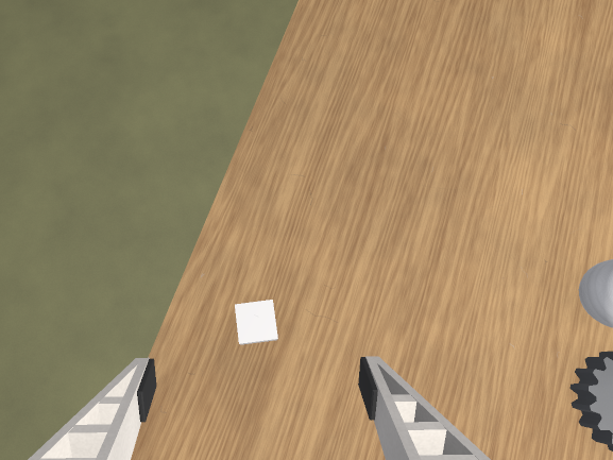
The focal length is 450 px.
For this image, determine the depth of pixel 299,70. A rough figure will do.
33 cm.
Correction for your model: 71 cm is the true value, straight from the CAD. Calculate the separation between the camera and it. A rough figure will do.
71 cm.
